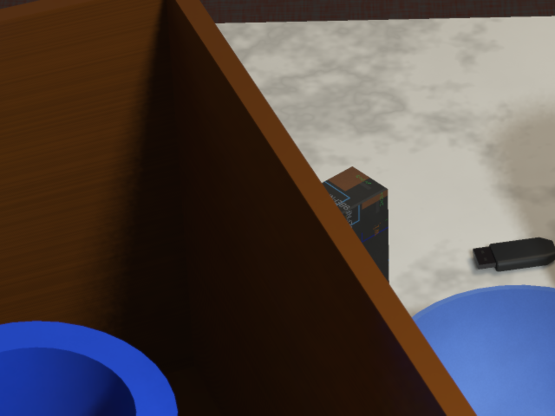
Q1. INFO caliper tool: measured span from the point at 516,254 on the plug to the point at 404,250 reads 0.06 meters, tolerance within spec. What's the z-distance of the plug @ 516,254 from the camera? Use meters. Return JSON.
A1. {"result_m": 1.25}

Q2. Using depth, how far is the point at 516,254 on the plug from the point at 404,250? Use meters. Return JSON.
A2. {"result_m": 0.06}

